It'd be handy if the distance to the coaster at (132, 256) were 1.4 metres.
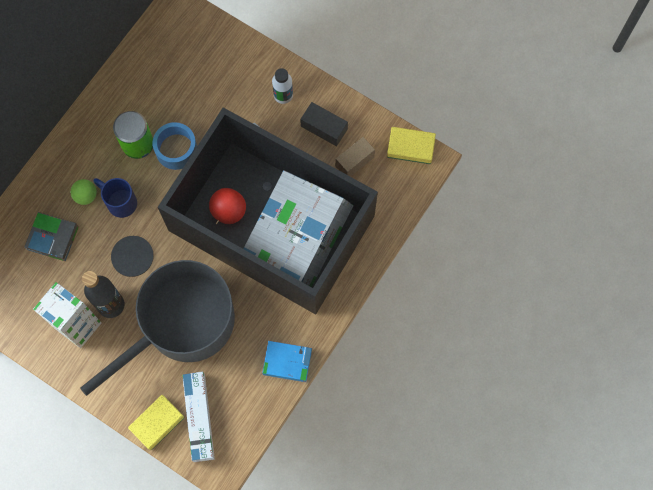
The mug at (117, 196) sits 2.5 metres from the camera.
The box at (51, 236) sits 2.5 metres from the camera.
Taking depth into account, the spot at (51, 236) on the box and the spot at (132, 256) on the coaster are 0.2 metres apart.
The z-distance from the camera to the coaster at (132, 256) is 2.5 metres.
